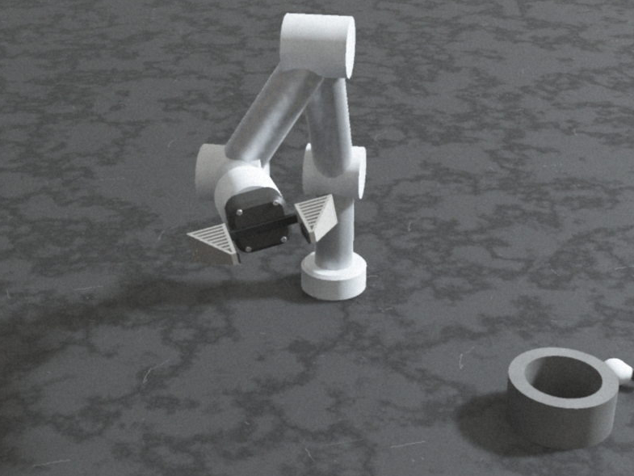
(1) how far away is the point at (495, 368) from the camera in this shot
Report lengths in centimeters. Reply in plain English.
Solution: 114.4 cm or so.
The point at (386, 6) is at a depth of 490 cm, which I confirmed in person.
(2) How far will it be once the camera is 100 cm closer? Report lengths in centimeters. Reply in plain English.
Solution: That comes to 390 cm.
